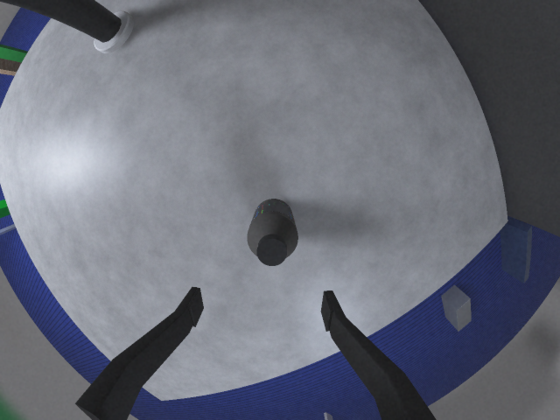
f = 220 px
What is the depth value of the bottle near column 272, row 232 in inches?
Approximately 9 inches
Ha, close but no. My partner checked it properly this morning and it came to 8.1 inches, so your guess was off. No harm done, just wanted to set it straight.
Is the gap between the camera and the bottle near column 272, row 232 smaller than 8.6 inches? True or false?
True
